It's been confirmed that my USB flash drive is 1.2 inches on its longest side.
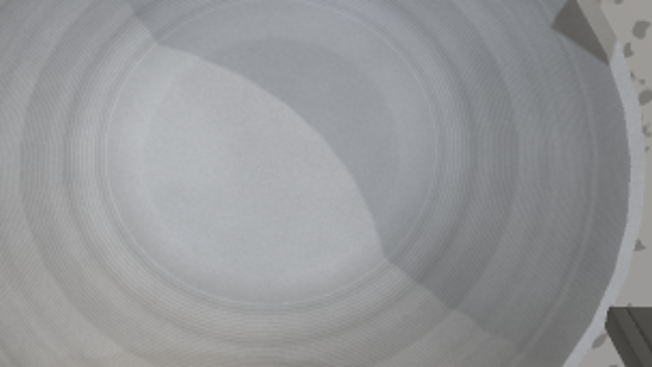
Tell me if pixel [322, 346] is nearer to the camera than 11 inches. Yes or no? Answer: yes
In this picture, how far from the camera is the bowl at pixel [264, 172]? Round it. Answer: 7 inches
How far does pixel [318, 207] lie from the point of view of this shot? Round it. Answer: 7 inches
